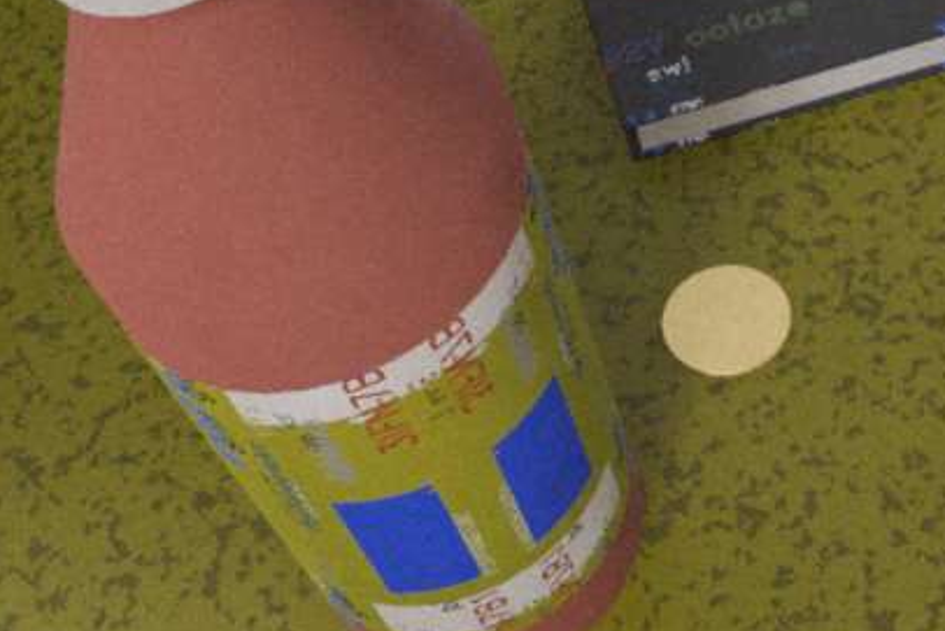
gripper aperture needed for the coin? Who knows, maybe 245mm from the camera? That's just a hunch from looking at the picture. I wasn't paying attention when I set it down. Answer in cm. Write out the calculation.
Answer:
Depth ≈ 30.5 cm
Edges: (662, 322), (790, 322)
Apparent span = 790 − 662 = 128 px
Focal length ≈ 1570 px
Actual span = depth × apparent span / focal length = 30.5 × 128 / 1570 = 2.5 cm
